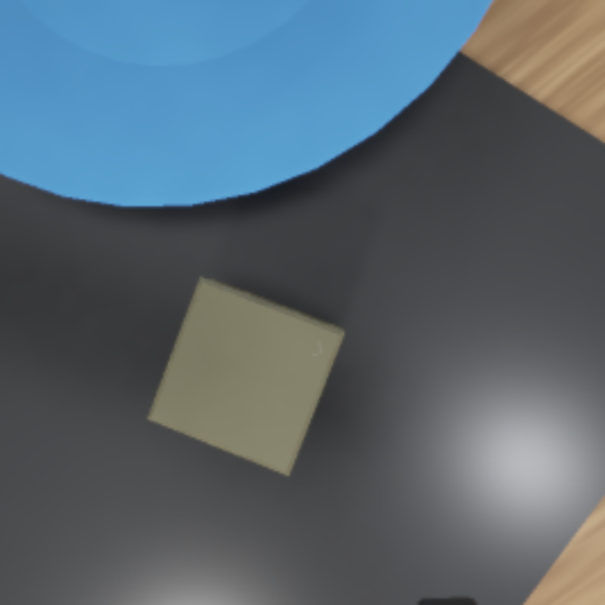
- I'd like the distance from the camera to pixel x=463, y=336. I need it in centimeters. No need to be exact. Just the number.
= 25
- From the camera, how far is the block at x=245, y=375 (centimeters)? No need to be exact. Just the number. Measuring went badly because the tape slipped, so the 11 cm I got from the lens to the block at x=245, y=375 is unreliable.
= 20
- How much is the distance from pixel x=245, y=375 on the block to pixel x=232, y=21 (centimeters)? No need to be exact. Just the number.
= 13
